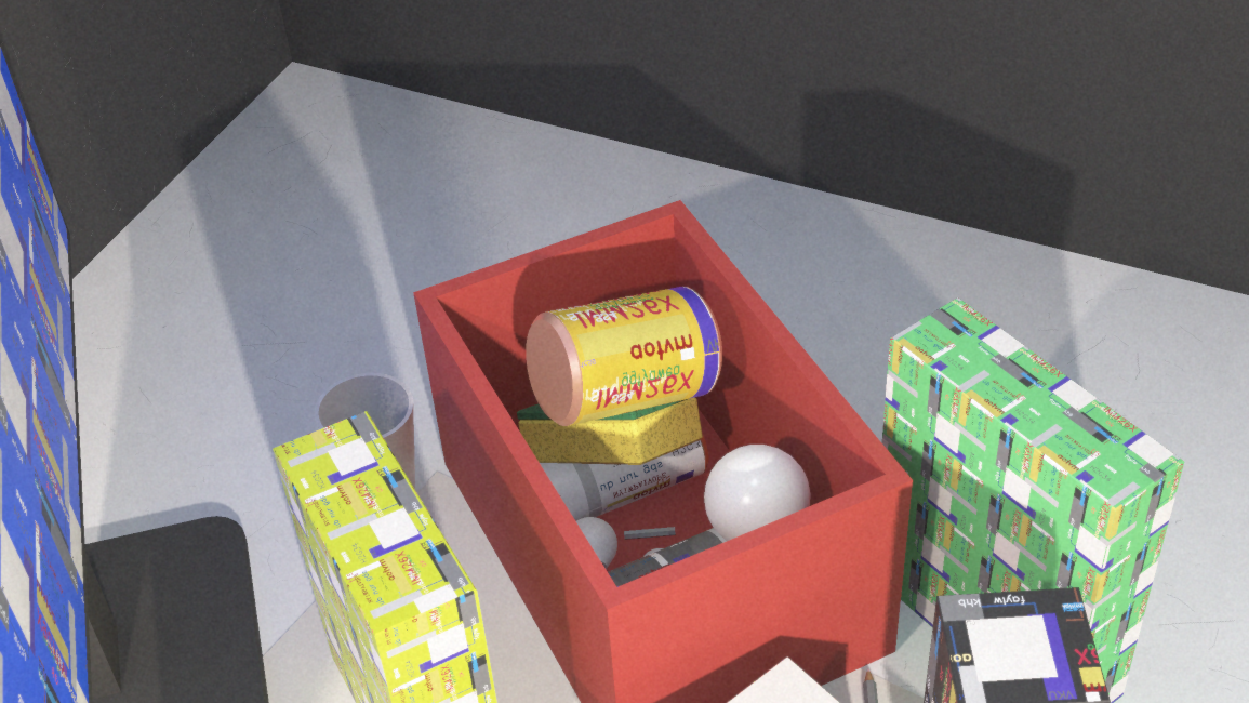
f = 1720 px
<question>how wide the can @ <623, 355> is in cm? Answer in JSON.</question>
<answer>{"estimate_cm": 7.2}</answer>
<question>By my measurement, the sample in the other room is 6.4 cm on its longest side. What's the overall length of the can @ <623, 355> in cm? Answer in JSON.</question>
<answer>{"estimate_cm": 12.5}</answer>
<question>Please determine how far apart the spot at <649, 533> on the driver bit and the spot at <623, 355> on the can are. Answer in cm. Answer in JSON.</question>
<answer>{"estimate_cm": 17.4}</answer>
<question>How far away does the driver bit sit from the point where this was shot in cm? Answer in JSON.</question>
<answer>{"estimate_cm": 120.6}</answer>
